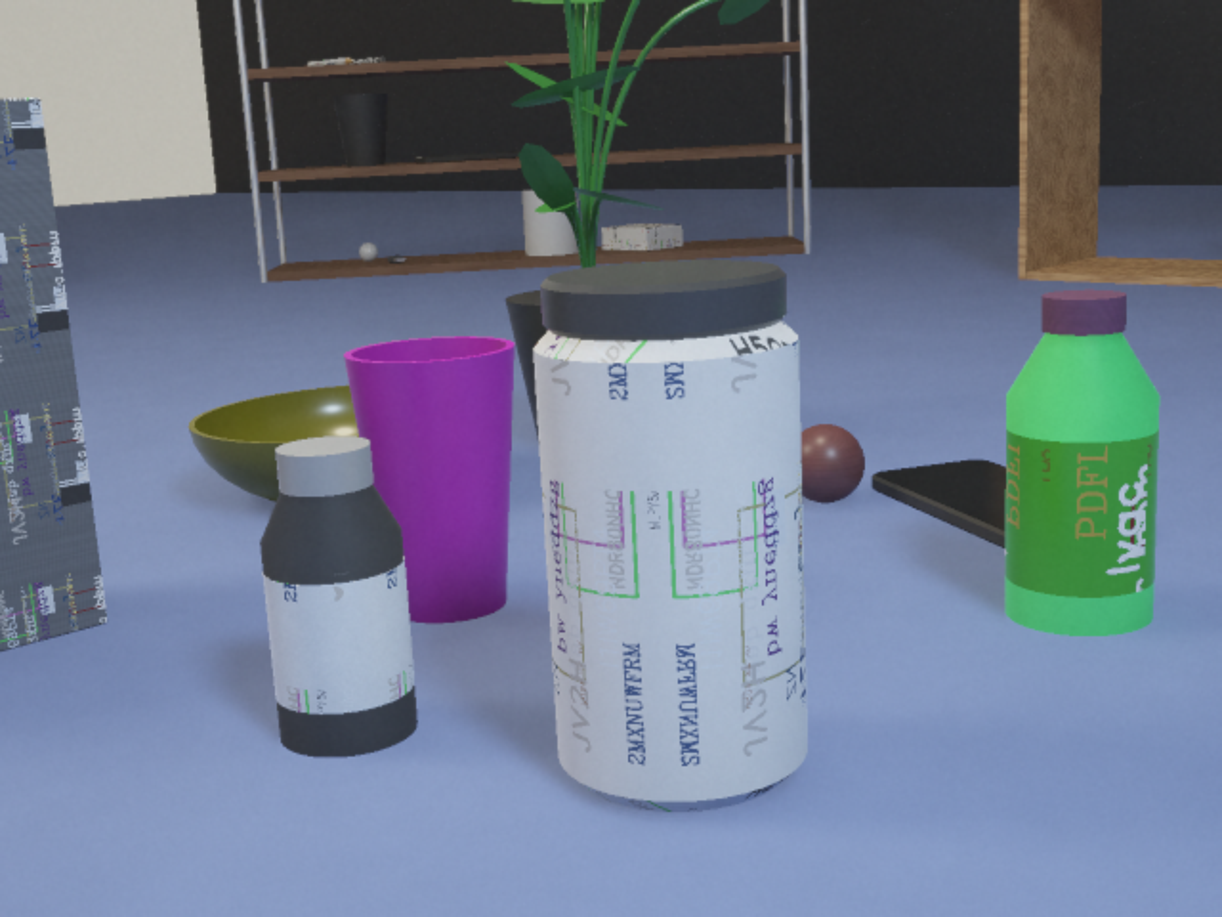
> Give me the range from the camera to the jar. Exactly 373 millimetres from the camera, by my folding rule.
It's 373 millimetres away.
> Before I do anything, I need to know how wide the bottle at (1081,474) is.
48 millimetres
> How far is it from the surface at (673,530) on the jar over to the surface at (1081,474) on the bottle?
I get 186 millimetres.
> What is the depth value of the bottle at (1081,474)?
496 millimetres from the camera.
